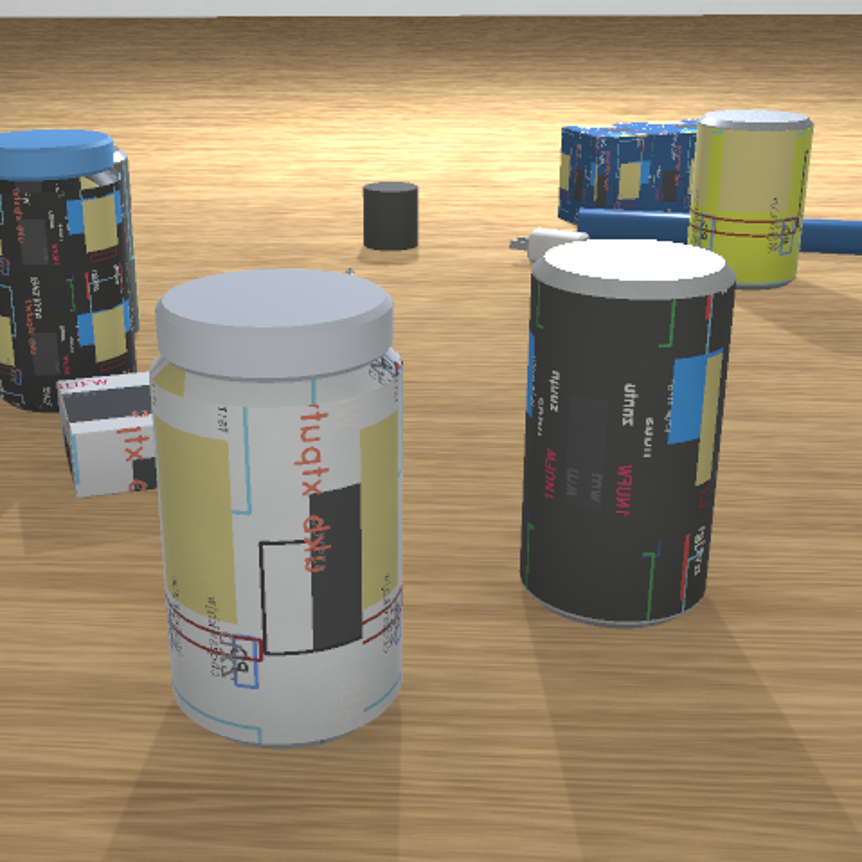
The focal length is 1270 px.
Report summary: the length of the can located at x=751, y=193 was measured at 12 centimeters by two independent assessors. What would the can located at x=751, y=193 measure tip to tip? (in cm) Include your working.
Physical size = 12.0 cm (your figure)
So the length is 12.0 cm.
